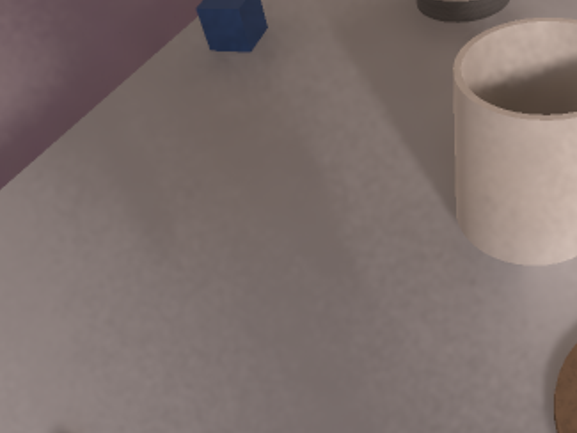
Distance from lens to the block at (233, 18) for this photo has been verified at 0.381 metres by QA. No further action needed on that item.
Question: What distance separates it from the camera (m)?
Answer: 0.381 metres

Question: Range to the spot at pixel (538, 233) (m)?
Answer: 0.226 metres

